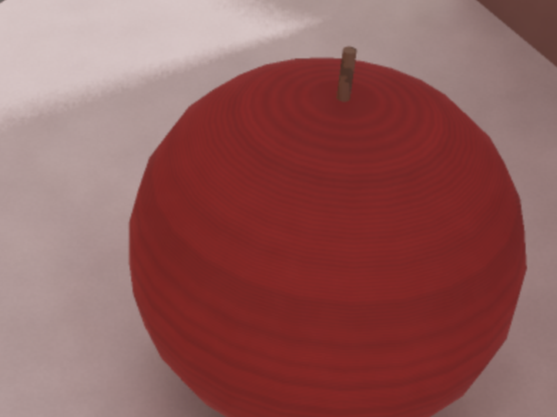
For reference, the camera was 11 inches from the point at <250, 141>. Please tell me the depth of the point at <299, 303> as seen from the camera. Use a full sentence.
The range from the camera to the point at <299, 303> is 10.5 inches.
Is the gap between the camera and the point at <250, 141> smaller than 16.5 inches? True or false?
True
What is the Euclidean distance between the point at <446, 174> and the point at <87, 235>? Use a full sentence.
A straight line from the point at <446, 174> to the point at <87, 235> would be 5.9 inches long.
